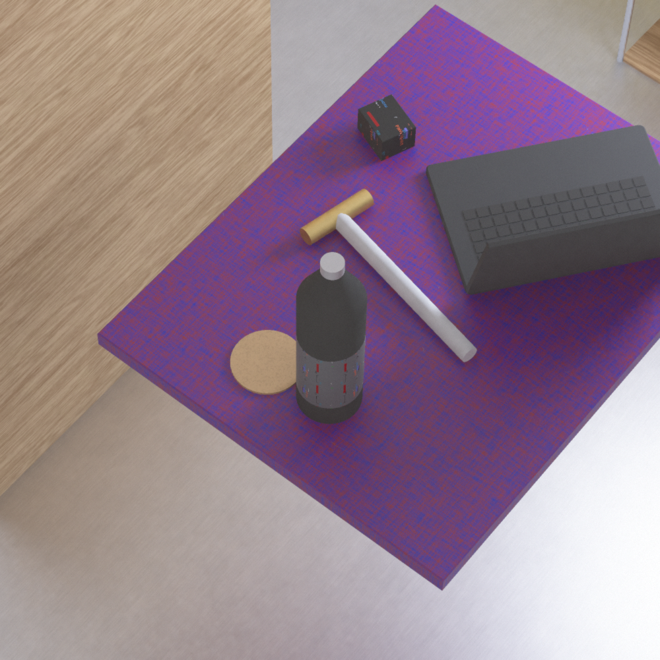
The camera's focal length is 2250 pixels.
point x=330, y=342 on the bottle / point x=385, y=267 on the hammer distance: 0.3 metres
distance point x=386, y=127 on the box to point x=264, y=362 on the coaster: 0.4 metres
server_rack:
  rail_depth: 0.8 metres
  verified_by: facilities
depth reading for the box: 3.1 metres
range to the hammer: 3 metres
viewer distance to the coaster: 3 metres
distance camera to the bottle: 2.8 metres
